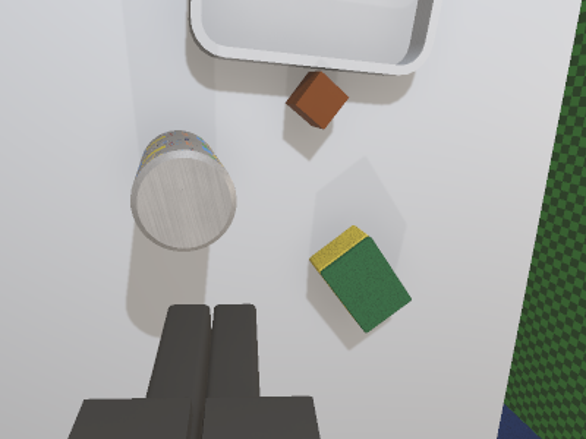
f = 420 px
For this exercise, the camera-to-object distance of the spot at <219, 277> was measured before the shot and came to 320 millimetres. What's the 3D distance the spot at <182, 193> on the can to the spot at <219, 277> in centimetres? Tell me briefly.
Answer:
Straight line: 13.6 centimetres.
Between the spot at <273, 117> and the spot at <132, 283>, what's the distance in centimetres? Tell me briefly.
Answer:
Straight line: 15.9 centimetres.
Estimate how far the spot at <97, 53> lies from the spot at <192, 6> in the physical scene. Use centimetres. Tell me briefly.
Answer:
6.7 centimetres
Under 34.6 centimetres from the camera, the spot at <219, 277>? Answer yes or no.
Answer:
Yes.
